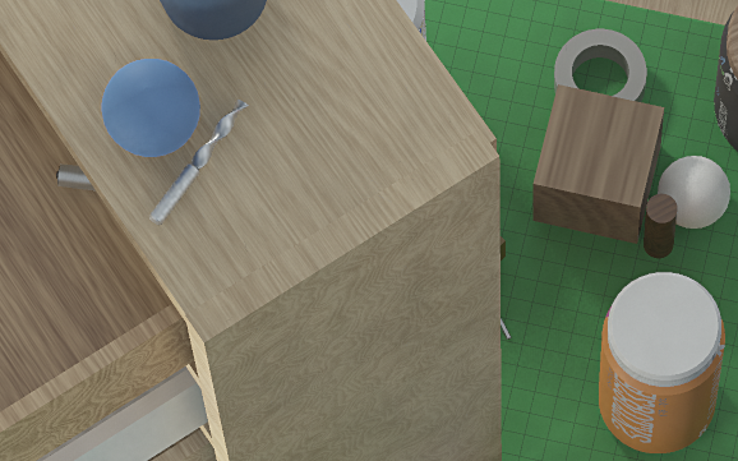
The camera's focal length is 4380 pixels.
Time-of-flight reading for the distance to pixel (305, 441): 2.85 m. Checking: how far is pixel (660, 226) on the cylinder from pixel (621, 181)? 0.04 m
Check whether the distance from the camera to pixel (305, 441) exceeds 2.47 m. yes
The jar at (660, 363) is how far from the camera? 3.05 m
